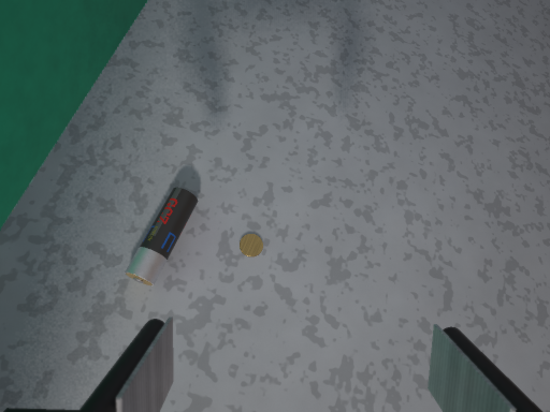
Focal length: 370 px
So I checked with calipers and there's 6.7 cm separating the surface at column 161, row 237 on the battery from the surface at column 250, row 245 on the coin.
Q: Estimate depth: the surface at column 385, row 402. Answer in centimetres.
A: about 25.7 cm
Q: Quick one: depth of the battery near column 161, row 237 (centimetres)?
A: about 25 cm
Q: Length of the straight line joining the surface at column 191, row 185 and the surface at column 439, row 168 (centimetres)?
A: about 23.6 cm
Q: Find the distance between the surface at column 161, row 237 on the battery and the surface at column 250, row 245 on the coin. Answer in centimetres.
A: 6.7 cm
